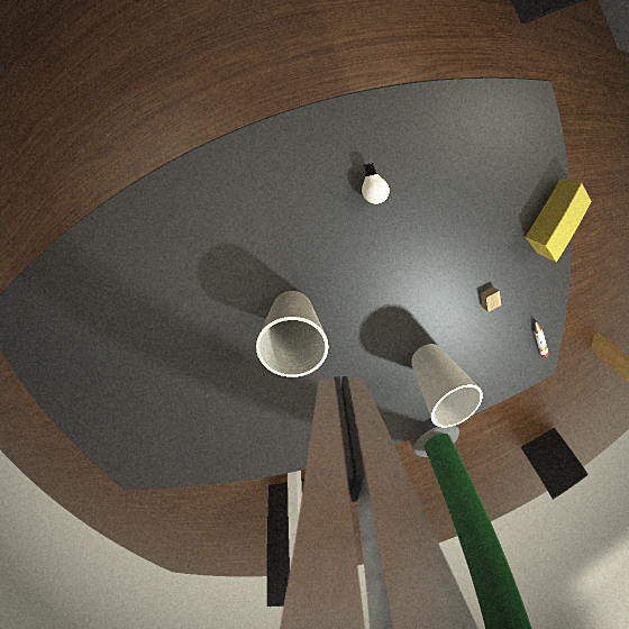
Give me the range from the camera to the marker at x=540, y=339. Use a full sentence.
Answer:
Measured from the camera, the marker at x=540, y=339 is 373 mm away.
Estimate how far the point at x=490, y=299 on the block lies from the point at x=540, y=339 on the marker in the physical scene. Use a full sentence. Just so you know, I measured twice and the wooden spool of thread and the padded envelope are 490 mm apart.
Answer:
The Euclidean distance from the point at x=540, y=339 on the marker to the point at x=490, y=299 on the block measures 157 mm.
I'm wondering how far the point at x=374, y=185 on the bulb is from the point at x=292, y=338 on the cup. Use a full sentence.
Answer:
The straight-line distance between the point at x=292, y=338 on the cup and the point at x=374, y=185 on the bulb is 182 mm.
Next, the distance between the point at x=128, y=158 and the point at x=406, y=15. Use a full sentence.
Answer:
From the point at x=128, y=158 to the point at x=406, y=15 it is 1223 mm.
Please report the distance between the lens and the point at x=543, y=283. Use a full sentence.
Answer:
In camera coordinates, the point at x=543, y=283 has a depth of 343 mm.
